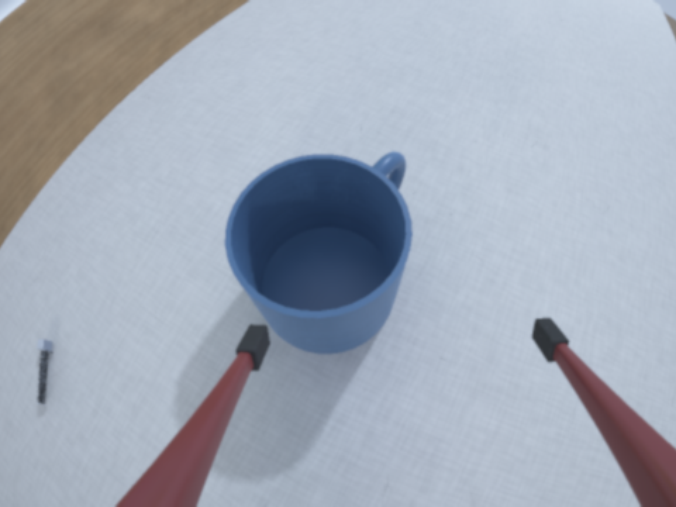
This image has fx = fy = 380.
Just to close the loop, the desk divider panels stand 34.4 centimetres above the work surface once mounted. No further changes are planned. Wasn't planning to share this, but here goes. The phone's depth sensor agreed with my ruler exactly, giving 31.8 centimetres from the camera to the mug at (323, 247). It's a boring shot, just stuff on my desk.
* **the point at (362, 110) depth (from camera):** 40 centimetres
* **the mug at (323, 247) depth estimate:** 31.8 centimetres
